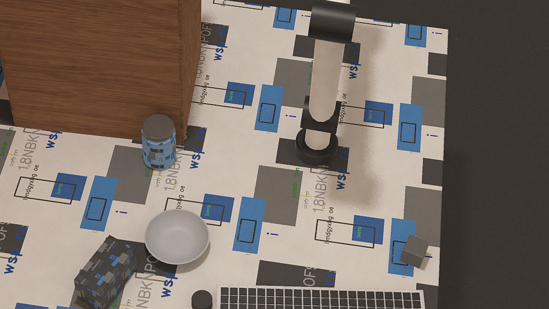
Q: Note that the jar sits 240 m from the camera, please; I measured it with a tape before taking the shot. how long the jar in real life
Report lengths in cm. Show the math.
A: 240 m can't be right, so I'll go by the picture.
Depth: about 235.6 cm
Opposite edges: (157, 114), (159, 169)
Apparent span = sqrt((159 - 157)^2 + (169 - 114)^2) = 55 px
Focal length: about 1050 px
Actual span = depth * apparent span / focal length = 235.6 * 55 / 1050 = 12.3 cm
